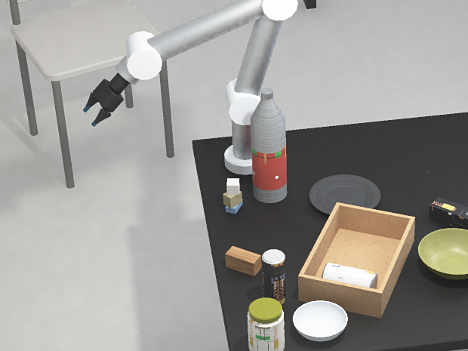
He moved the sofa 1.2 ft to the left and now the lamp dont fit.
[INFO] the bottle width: 0.3 ft
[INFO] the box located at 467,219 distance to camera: 10.6 ft
